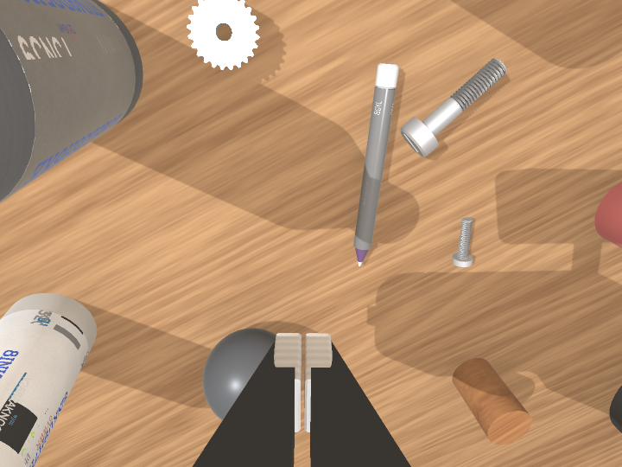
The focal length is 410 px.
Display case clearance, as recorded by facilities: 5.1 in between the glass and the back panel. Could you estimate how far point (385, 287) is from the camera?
I'd estimate 9.8 in.
